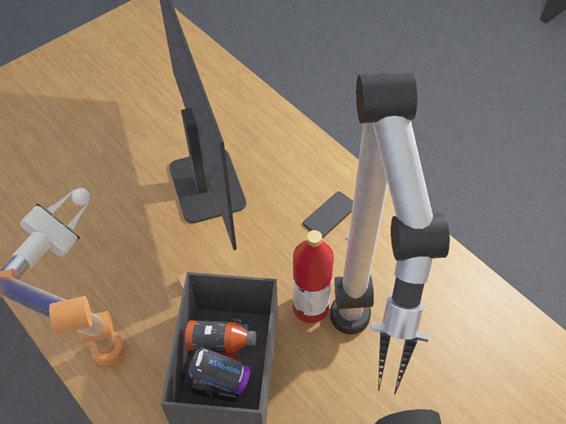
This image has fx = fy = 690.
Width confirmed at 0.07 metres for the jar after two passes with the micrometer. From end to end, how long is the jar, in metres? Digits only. 0.14
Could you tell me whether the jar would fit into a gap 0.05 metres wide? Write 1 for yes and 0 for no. 0
